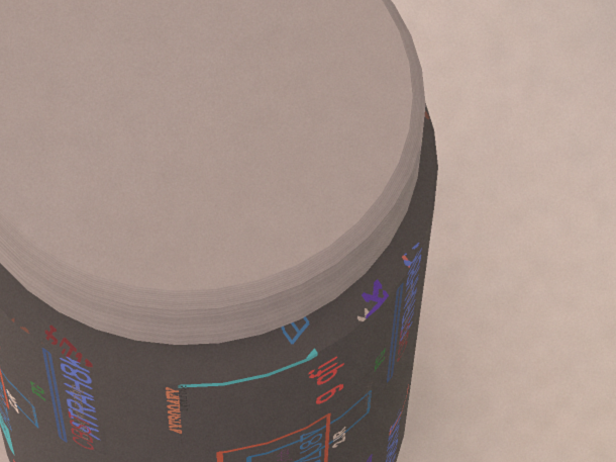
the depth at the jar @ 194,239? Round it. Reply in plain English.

Close to 32 centimetres.

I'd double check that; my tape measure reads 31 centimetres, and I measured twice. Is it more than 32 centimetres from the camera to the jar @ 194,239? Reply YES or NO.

NO.

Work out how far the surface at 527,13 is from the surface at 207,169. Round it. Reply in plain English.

It comes to 16 centimetres.

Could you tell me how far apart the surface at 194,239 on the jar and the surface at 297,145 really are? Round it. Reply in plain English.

Straight line: 2 centimetres.

